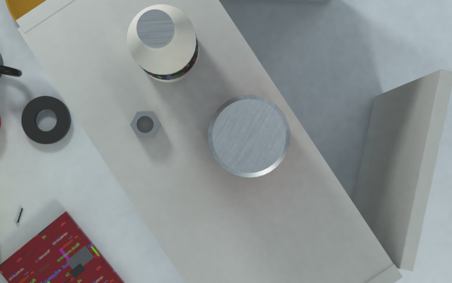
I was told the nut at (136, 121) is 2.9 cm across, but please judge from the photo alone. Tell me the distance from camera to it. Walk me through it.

Actual size ≈ 3.0 cm
Opposite edges: (130, 125), (160, 124)
Size in the image = √((160 - 130)² + (125 - 124)²) = 30 px
Focal length ≈ 1280 px
Depth = focal length · actual size / size in the image = 1280 · 3.0 / 30 = 128.0 cm
